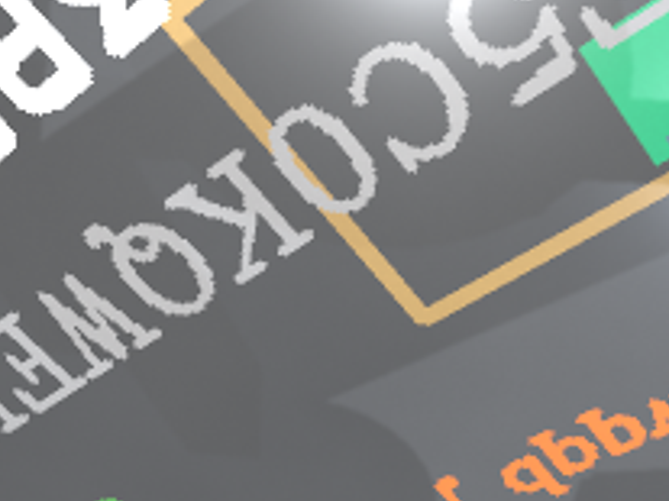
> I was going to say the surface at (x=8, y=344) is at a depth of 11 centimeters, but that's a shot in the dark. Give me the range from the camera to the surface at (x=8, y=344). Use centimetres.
approx. 14.2 centimeters
